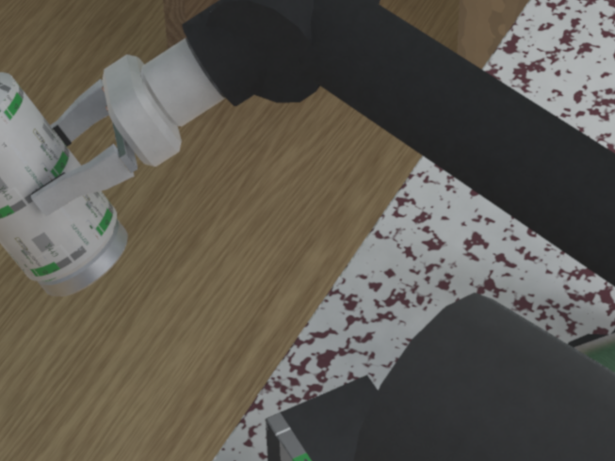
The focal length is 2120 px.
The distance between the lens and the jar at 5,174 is 1.413 m.
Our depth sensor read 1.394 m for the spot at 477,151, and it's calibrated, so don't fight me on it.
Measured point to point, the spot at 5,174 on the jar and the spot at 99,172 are 0.071 m apart.
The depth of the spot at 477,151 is 1.394 m.
